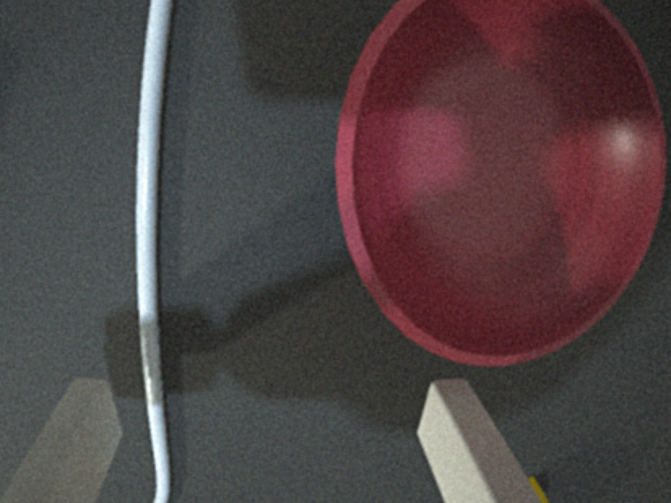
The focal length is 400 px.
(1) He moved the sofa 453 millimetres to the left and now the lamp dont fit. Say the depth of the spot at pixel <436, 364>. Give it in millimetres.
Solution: 128
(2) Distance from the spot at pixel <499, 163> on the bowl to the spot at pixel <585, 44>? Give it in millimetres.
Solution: 43
